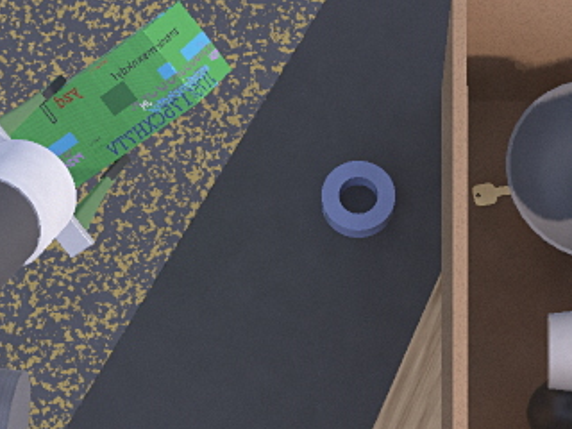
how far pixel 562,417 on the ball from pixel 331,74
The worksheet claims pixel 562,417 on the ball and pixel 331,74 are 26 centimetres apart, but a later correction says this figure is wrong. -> approx. 36 centimetres
